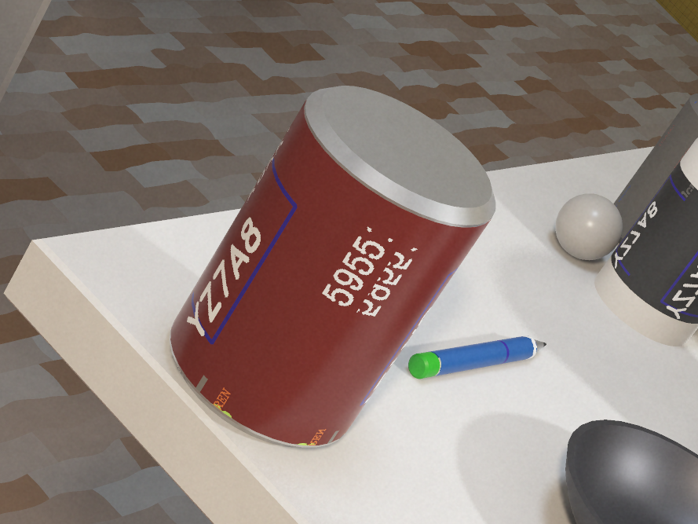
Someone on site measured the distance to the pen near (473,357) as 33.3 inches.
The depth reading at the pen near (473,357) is 33.3 inches.
